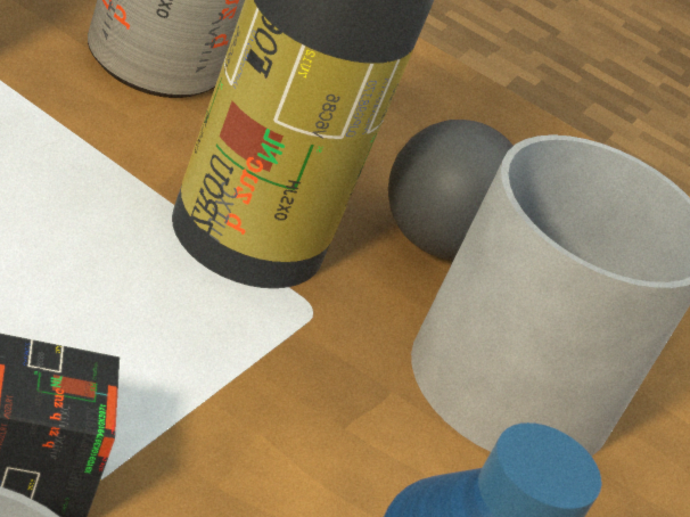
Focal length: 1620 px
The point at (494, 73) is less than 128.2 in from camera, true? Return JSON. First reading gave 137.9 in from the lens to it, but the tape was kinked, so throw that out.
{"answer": true}
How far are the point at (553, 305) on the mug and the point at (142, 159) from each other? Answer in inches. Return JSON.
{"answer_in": 8.2}
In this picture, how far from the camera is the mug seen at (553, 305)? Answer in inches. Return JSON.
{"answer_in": 23.3}
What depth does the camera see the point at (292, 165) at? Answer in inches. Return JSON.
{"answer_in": 24.6}
